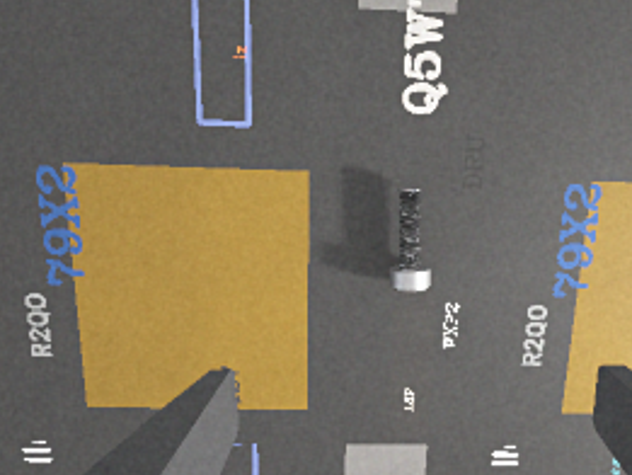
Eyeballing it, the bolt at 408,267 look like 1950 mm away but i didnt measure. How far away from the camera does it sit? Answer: About 197 mm.
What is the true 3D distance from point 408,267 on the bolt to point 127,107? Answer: About 117 mm.
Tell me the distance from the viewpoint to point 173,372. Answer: About 221 mm.
